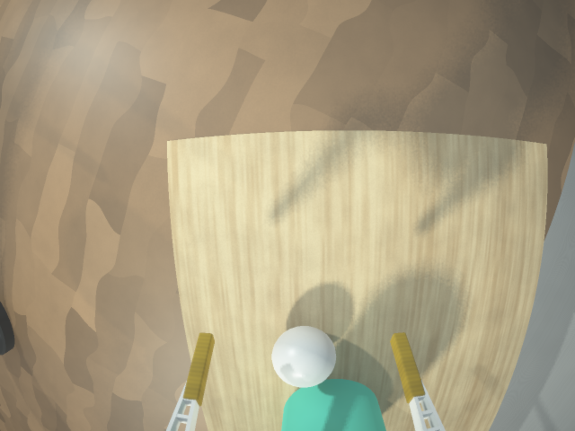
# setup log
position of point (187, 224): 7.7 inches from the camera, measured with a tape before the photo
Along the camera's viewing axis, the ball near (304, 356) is 6.4 inches out.
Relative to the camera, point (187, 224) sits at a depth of 7.7 inches.
